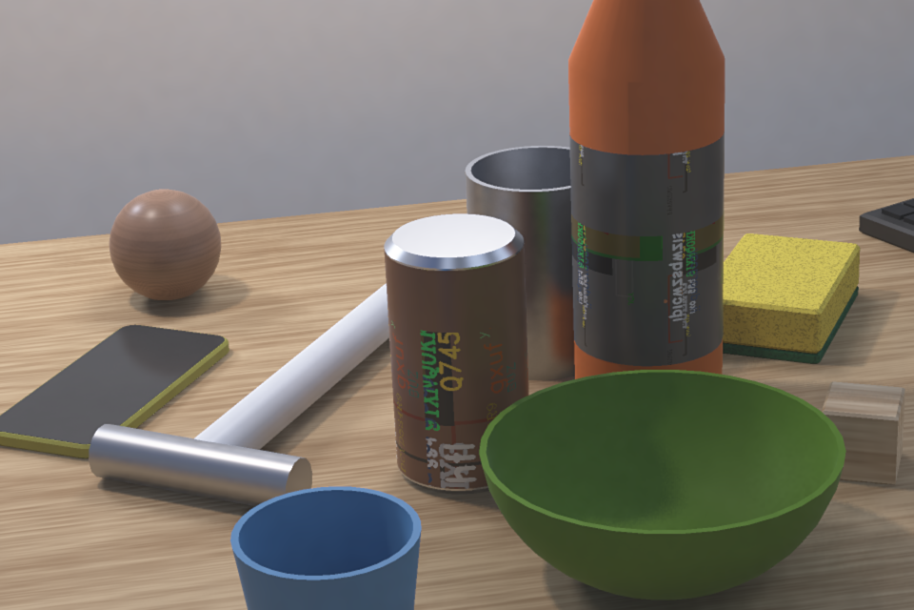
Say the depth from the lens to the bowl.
93.5 cm
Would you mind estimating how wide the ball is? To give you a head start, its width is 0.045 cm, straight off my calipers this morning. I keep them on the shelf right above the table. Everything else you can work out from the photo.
0.045 cm can't be right. It looks like about 6.6 cm.
